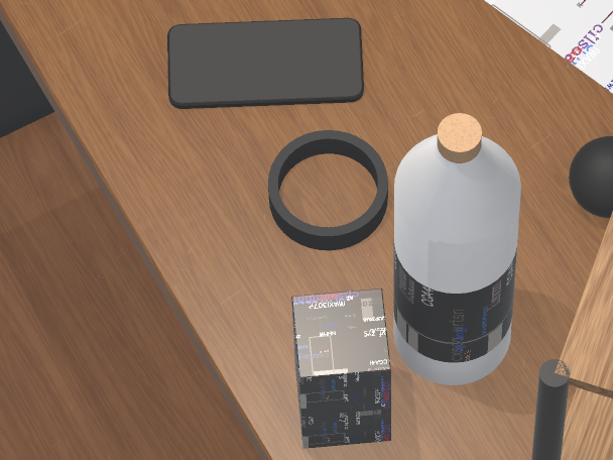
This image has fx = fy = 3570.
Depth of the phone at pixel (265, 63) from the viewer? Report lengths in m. Its depth is about 2.77 m.
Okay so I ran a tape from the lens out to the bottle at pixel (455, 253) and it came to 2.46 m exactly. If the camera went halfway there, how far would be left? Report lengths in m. Going by the figure you gave, it's 1.23 m.
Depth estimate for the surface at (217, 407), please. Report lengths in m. 3.63 m.
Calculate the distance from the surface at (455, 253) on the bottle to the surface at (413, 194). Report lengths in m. 0.05 m
